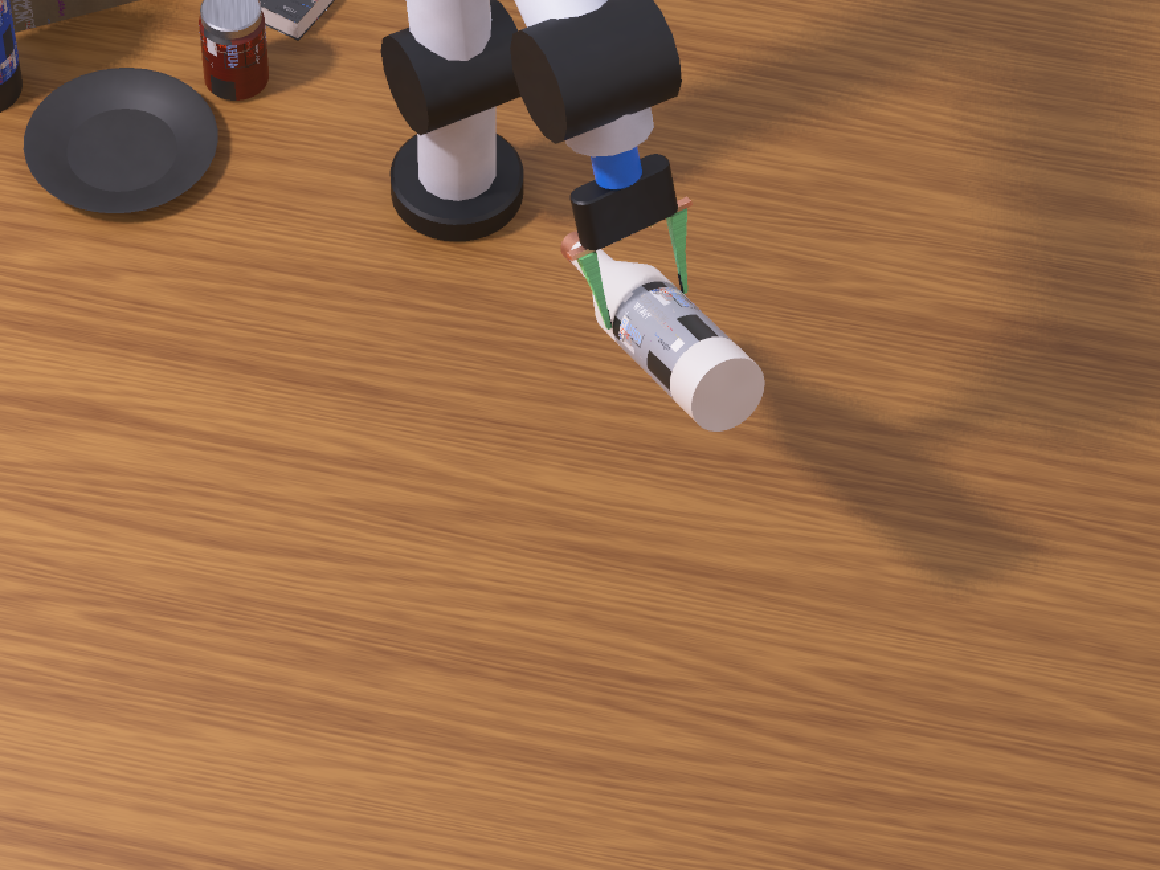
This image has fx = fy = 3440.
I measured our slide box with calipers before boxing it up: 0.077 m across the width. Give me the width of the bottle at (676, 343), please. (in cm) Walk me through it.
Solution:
Distance ≈ 314.8 cm
Edges: (640, 366), (697, 309)
Span in pixels = √((697 - 640)² + (366 - 309)²) = 81 px
Physical span = distance · span in pixels / focal length = 314.8 · 81 / 3440 = 7.4 cm
